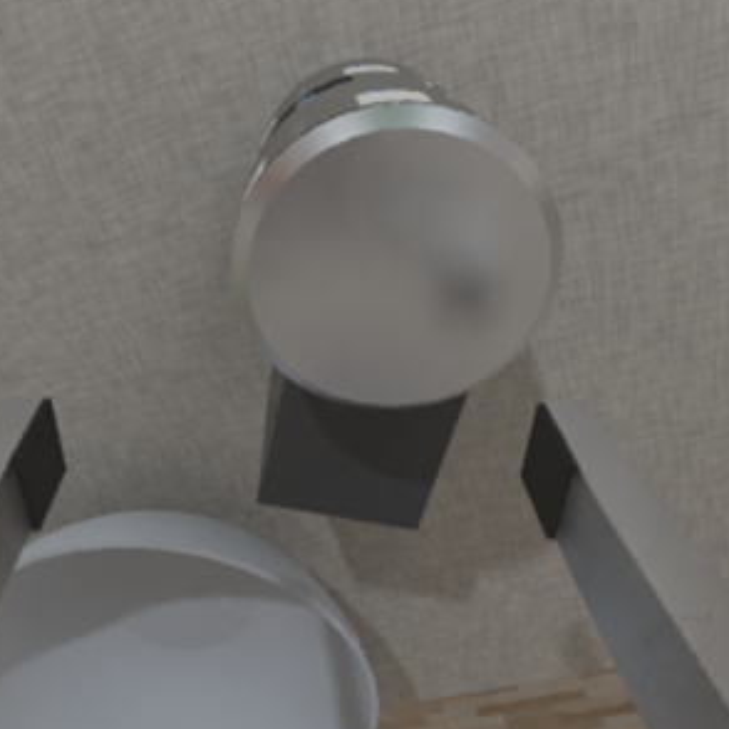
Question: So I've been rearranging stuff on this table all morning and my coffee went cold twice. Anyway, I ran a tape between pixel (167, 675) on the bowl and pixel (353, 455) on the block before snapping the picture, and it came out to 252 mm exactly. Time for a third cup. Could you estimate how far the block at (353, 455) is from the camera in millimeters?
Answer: About 220 mm

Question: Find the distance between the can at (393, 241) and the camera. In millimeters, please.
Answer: About 145 mm

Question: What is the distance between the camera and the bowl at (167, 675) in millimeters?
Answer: About 387 mm

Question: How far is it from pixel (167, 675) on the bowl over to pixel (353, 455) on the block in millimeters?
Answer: 252 mm

